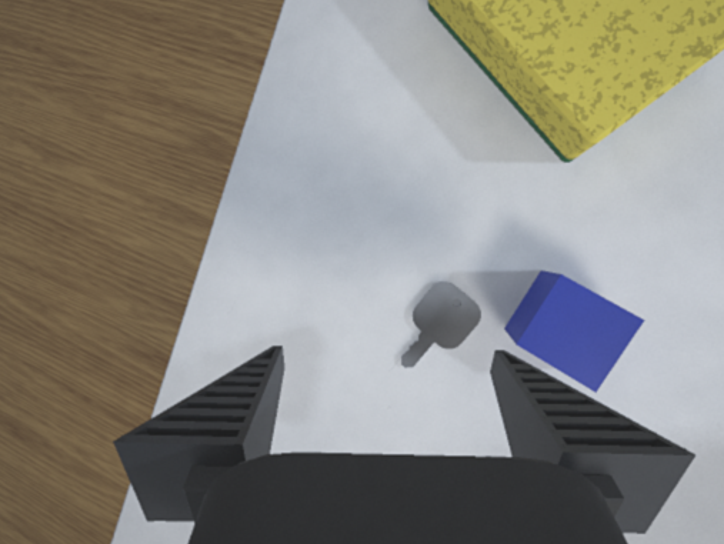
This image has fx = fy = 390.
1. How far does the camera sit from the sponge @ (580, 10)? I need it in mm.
~143 mm.
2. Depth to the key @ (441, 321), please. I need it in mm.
~193 mm.
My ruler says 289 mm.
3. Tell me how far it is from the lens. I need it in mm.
289 mm.
